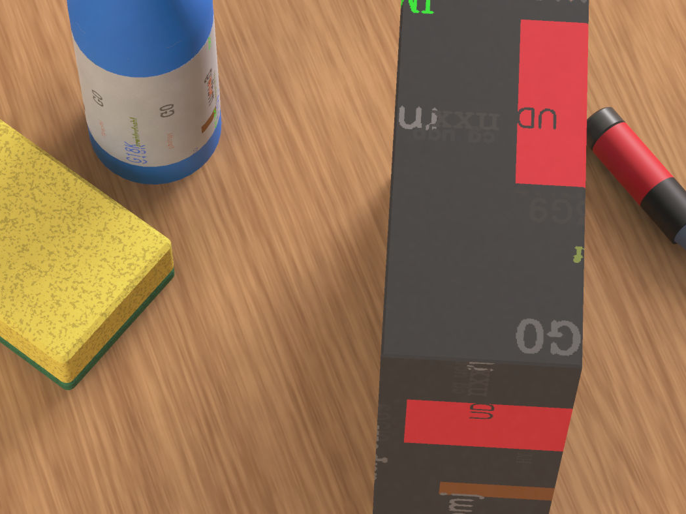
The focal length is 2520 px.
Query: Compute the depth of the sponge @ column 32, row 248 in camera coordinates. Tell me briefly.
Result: About 95.9 centimetres.
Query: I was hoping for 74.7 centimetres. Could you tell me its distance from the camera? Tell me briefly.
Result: Roughly 95.9 centimetres from the viewpoint.
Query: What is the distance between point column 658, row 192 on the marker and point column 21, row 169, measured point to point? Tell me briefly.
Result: 24.7 centimetres or so.
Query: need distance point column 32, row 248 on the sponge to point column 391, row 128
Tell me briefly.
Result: Just about 15.6 centimetres.
